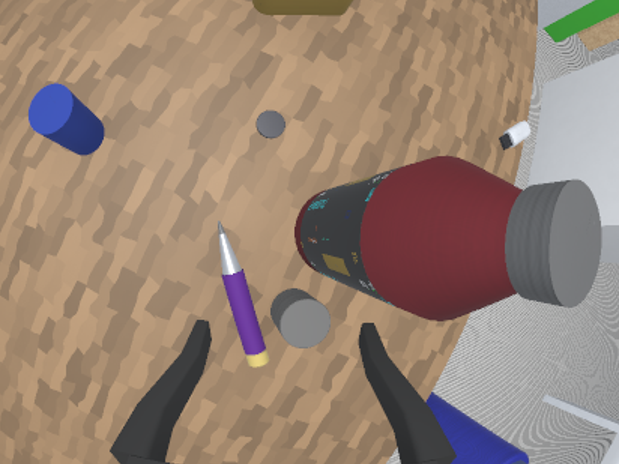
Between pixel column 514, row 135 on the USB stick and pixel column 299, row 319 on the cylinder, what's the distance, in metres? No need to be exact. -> roughly 0.25 metres
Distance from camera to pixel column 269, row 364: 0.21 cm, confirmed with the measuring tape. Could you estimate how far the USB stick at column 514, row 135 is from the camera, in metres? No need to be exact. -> roughly 0.25 metres
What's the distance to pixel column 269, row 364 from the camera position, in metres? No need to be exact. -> That 0.21 cm doesn't fit this picture. I'd estimate 0.21 metres.
